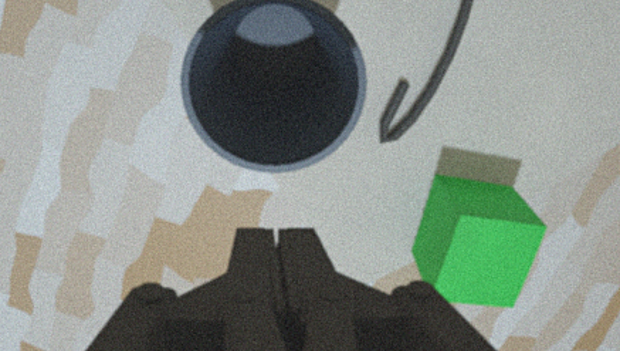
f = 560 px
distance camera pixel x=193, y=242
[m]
0.324 metres

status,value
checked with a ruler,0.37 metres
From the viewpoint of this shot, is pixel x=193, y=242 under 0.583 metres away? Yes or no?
yes

